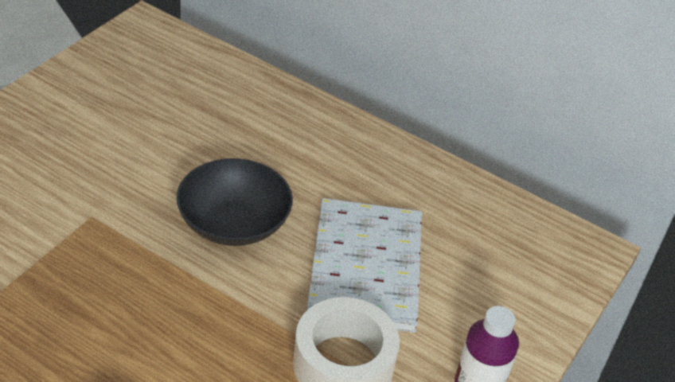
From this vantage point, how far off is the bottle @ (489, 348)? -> The depth is 41.9in.
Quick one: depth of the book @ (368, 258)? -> 48.8in from the camera.
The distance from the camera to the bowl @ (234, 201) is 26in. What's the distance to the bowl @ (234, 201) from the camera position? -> The stated value is 26in.
